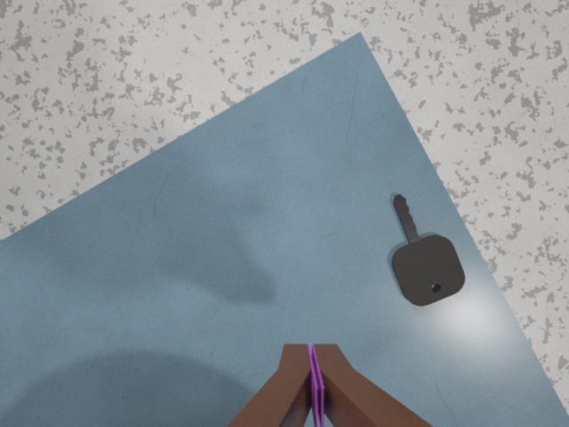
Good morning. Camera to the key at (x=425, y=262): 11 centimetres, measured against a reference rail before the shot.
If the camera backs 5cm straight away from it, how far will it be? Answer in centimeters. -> Going by the figure you gave, it's 16cm.
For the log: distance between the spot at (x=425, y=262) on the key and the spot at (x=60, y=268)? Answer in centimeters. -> I get 12.6cm.
